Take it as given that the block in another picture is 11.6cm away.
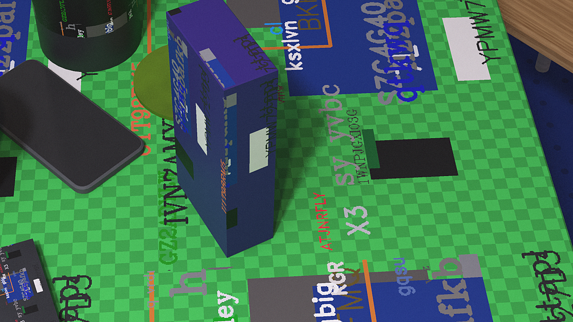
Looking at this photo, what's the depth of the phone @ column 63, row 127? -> about 91.6cm
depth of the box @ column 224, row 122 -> about 73.4cm
